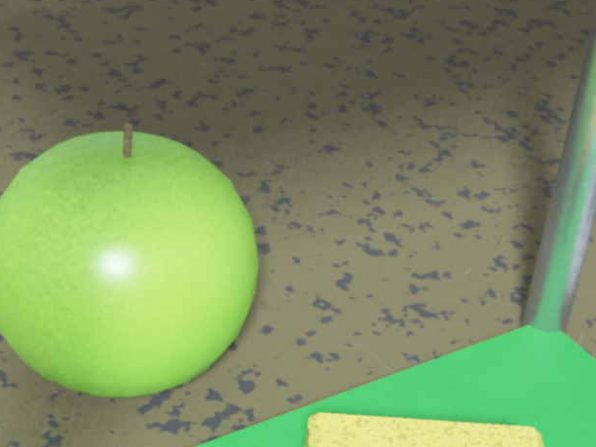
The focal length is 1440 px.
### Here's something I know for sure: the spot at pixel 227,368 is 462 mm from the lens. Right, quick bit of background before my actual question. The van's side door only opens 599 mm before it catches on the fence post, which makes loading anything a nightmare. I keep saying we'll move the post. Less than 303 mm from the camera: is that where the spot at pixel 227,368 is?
No.

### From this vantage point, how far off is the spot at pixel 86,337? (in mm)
403 mm.

